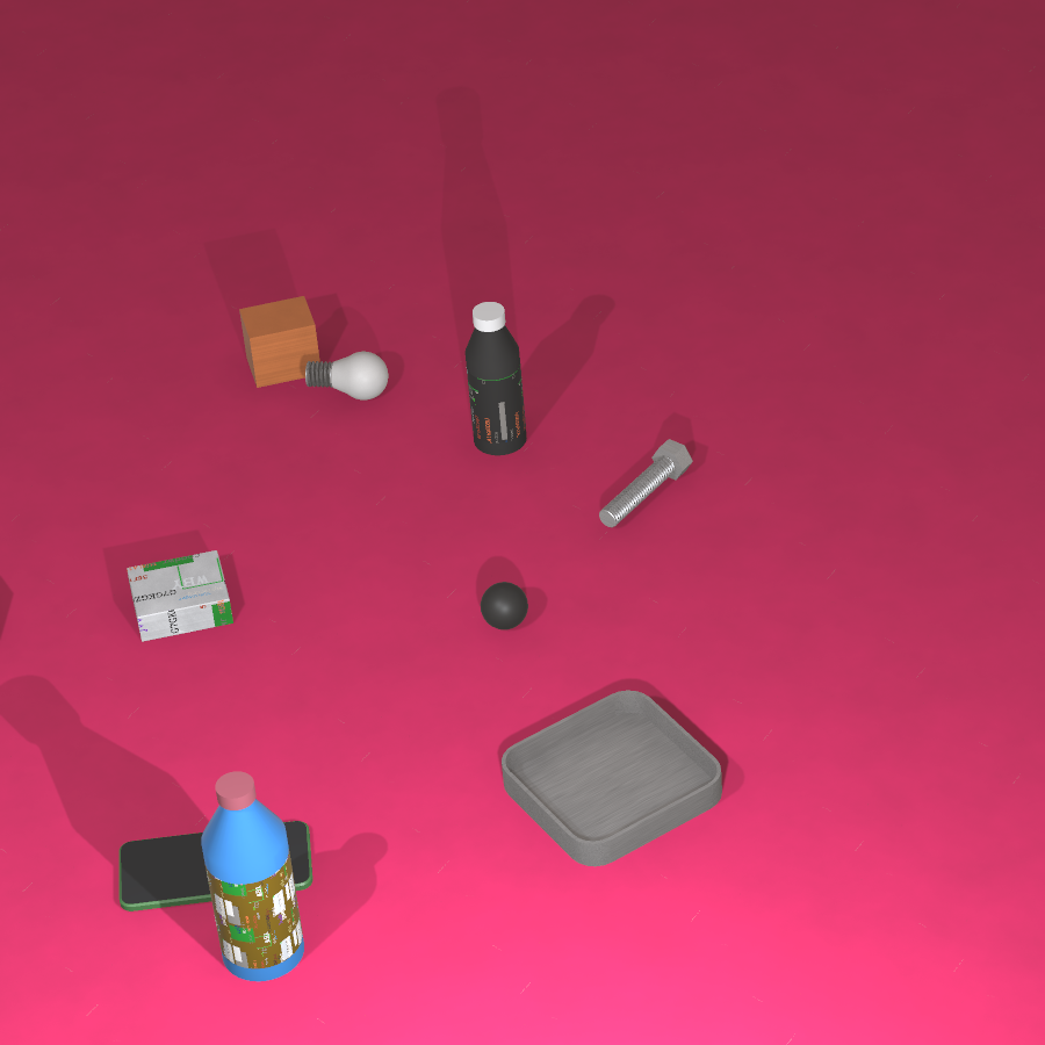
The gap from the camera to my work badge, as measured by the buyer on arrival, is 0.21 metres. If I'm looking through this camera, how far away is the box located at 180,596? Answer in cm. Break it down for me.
Physical size: about 8.3 cm
Opposite edges: (133, 604), (226, 586)
Size in the image = sqrt((226 - 133)^2 + (604 - 586)^2) = 95 px
Focal length: about 3330 px
Distance from the camera = focal length * physical size / size in the image = 3330 * 8.3 / 95 = 290.9 cm
